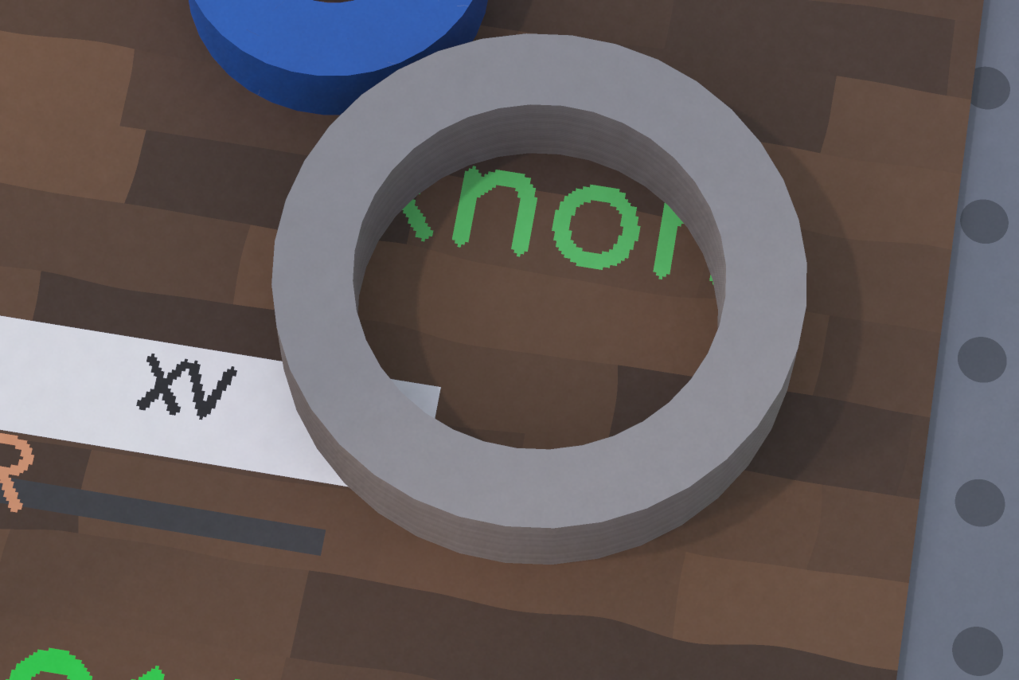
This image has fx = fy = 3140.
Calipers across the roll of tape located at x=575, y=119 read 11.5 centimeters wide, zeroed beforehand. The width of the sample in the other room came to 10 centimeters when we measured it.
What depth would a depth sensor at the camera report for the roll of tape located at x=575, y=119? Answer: 69.9 centimeters.
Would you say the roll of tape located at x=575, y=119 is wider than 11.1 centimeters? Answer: Yes.
